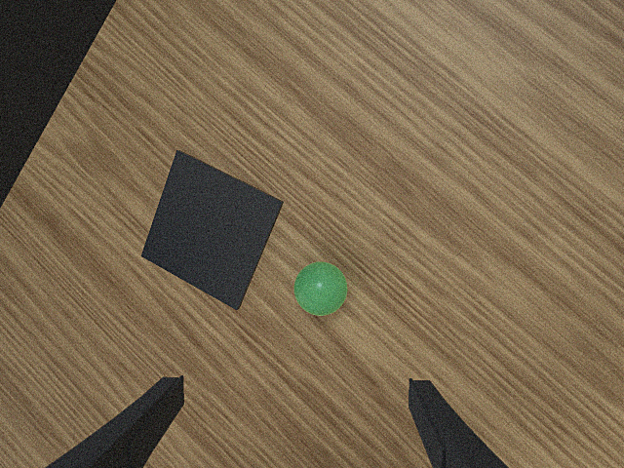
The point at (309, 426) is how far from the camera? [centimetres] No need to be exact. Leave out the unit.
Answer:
39
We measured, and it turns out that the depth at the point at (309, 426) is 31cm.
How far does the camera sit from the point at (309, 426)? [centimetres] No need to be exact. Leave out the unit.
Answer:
31
